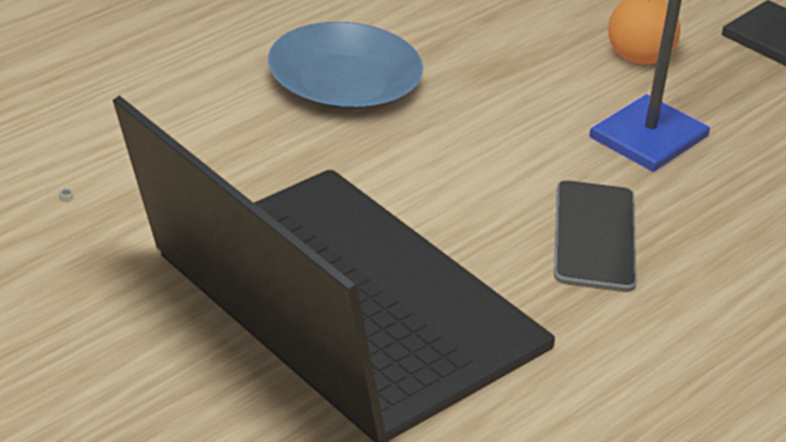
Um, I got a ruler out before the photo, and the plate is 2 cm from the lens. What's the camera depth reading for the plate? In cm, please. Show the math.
2 cm can't be right, so I'll go by the picture.
Physical span ≈ 16.1 cm
Edges: (268, 64), (422, 64)
Span in pixels = 422 - 268 = 154 px
Focal length ≈ 1880 px
Distance = focal length * physical span / span in pixels = 1880 * 16.1 / 154 = 196.5 cm
